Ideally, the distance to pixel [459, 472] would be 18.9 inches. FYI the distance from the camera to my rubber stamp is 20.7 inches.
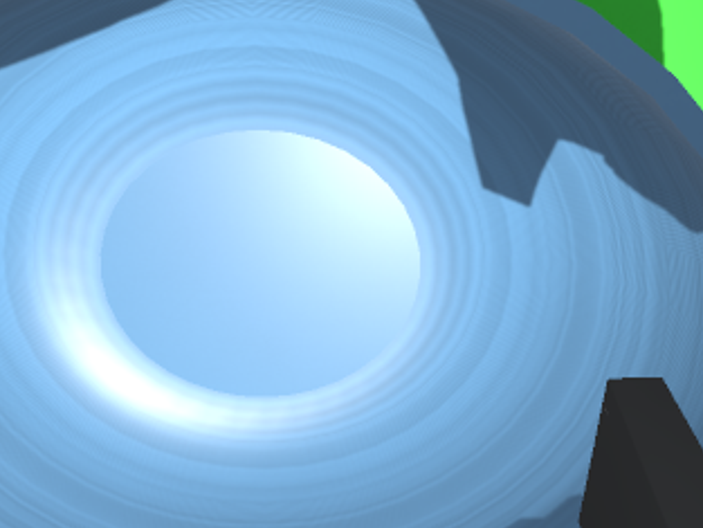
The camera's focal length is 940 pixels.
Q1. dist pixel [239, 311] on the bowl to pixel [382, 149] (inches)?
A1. About 1.5 inches.

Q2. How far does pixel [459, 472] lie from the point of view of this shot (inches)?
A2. 6.8 inches.

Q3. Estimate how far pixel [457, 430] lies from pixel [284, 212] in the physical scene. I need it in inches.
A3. 2.1 inches

